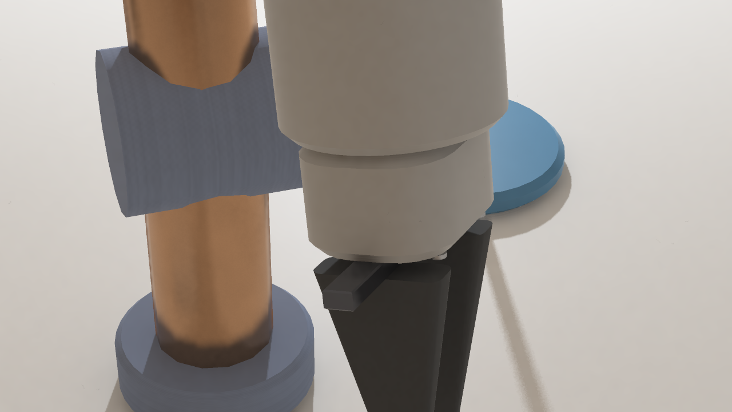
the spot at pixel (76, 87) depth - 119.5 centimetres
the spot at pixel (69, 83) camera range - 120 centimetres
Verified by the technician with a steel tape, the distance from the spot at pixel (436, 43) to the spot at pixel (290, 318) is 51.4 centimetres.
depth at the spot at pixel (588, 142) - 113.4 centimetres
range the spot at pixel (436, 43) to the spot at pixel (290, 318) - 51.4 centimetres
